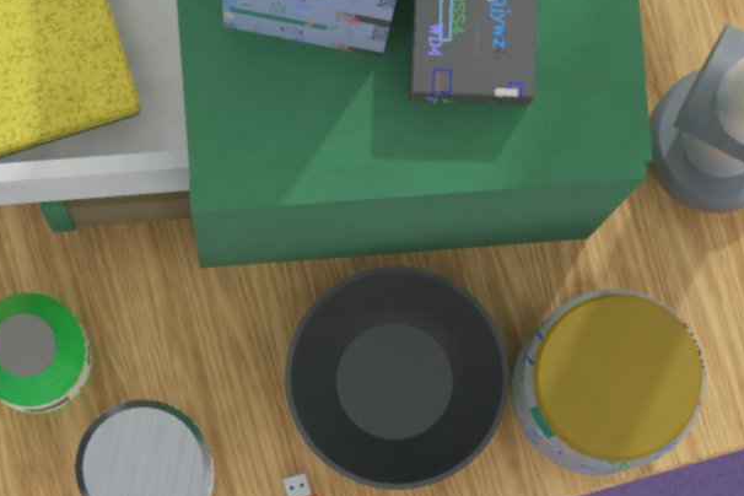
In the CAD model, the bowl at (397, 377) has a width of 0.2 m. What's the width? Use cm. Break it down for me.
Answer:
Actual span ~ 20.0 cm (from the question)
Answer: 20.0 cm
